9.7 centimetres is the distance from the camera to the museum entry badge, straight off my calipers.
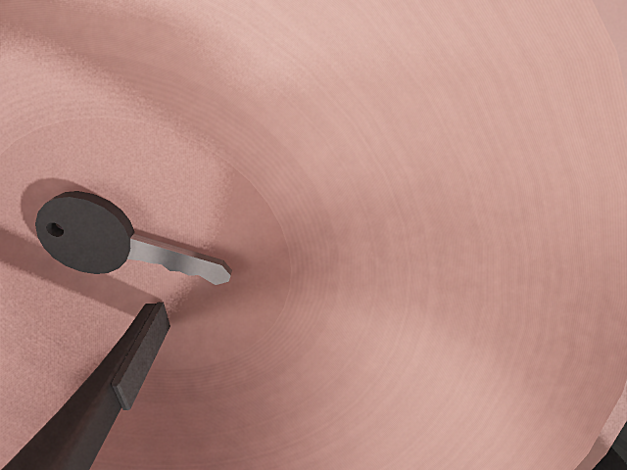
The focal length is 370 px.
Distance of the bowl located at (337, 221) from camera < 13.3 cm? Yes
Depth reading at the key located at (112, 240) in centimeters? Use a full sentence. The key located at (112, 240) is at a depth of 9.1 cm.
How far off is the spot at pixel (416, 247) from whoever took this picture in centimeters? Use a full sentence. The camera depth at the spot at pixel (416, 247) is 7.6 cm.
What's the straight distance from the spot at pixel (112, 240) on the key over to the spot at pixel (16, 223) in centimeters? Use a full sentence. Measured point to point, the spot at pixel (112, 240) on the key and the spot at pixel (16, 223) are 2.5 cm apart.
